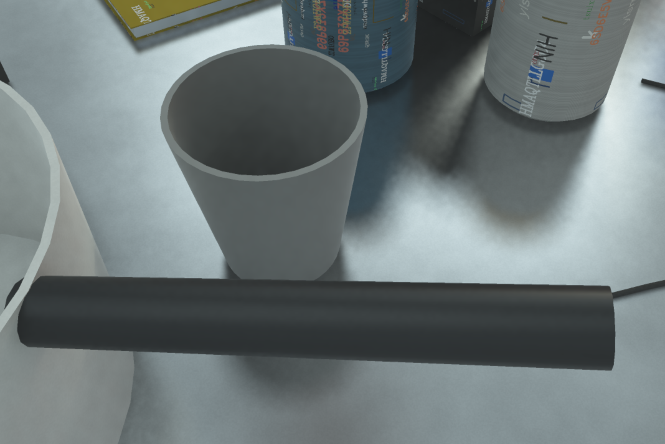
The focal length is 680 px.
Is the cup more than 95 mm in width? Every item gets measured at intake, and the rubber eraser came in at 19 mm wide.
No
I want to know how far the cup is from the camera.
About 348 mm
